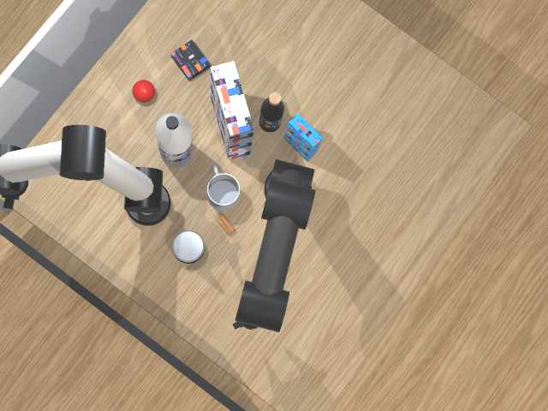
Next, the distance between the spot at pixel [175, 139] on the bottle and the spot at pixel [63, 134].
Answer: Roughly 0.41 meters in a straight line.
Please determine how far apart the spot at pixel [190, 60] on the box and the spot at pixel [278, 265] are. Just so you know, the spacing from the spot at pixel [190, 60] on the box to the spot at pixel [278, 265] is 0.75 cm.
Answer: That 0.75 cm doesn't fit this picture. I'd estimate 0.75 meters.
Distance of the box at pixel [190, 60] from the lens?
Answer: I'd estimate 2.73 meters.
